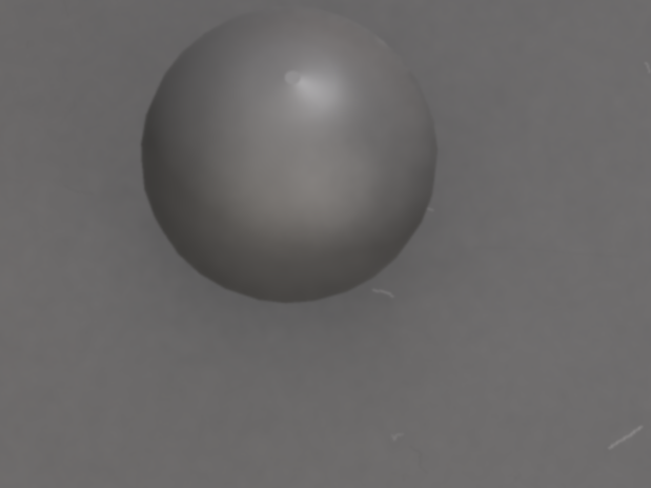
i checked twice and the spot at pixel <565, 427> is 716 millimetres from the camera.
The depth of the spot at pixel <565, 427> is 716 millimetres.
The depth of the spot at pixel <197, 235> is 694 millimetres.
